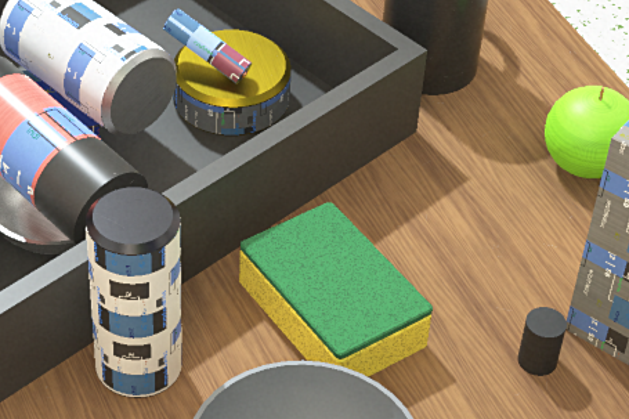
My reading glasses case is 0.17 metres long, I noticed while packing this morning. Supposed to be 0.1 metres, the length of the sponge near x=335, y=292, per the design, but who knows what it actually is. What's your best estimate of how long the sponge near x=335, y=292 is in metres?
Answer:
0.116 metres.
